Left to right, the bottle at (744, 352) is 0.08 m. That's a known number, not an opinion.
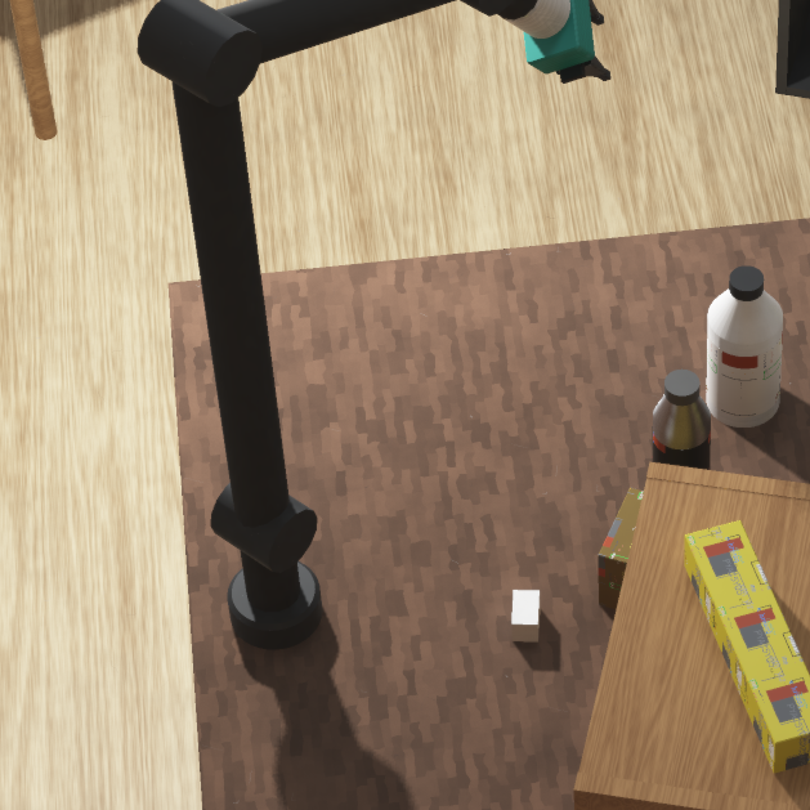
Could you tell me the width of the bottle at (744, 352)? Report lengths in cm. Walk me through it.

Actual size ≈ 8.0 cm (as stated)
There's nothing to calculate: the width is 8.0 cm.
